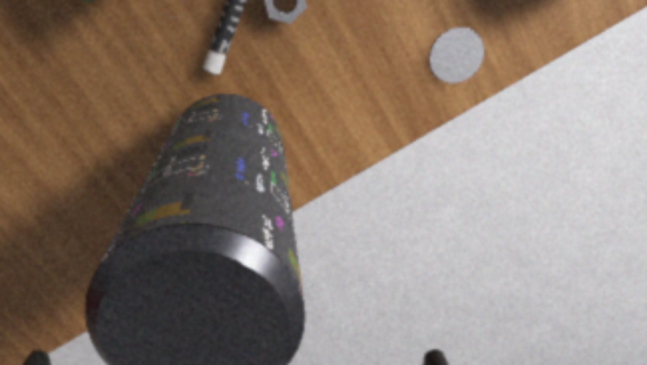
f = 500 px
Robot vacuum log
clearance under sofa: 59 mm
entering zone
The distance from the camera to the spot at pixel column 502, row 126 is 1121 mm.
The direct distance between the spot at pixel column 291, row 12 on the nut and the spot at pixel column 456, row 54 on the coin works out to 77 mm.
